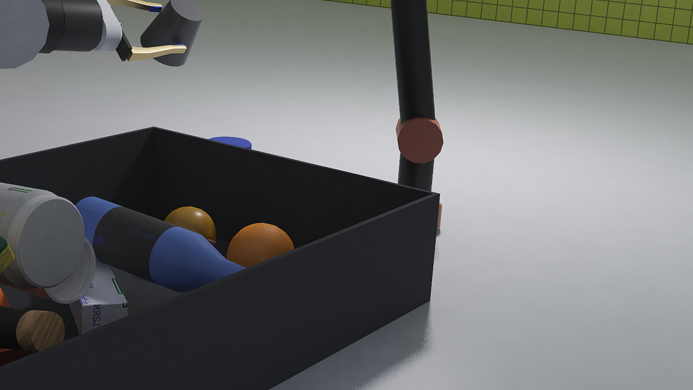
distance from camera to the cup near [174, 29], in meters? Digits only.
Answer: 1.57
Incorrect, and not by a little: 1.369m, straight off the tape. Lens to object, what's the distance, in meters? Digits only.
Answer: 1.369
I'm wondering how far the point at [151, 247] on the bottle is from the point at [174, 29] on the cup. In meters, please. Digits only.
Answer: 0.471
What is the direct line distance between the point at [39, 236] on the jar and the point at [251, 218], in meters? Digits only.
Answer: 0.376
